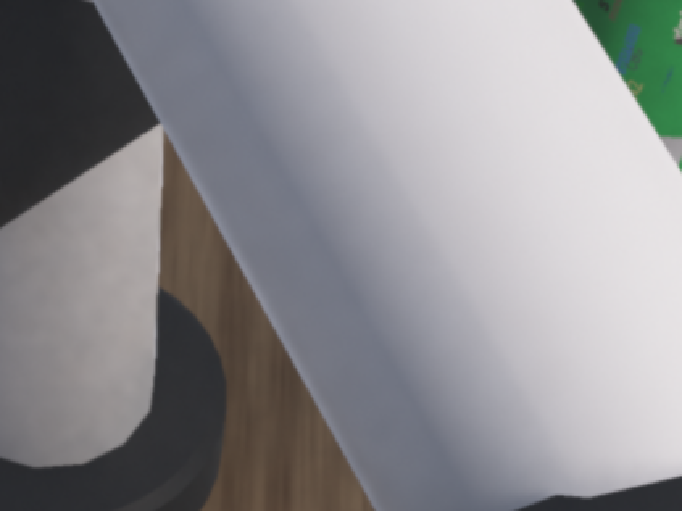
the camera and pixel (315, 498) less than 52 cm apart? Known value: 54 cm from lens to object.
no
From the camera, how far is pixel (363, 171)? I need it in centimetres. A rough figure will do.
24 cm
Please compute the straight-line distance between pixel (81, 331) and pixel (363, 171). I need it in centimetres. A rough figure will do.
22 cm
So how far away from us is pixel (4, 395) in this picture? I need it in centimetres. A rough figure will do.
46 cm
